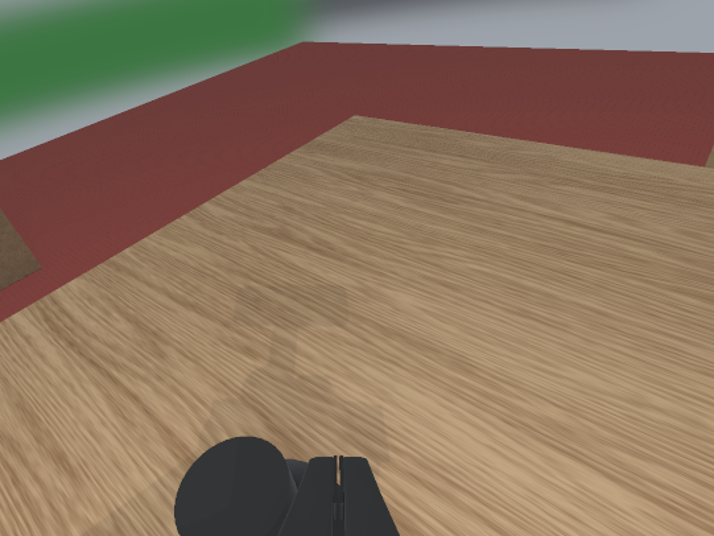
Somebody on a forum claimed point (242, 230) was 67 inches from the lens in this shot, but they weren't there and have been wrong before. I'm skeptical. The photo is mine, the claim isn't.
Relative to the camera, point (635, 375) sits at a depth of 11 inches.
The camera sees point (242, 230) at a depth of 18 inches.
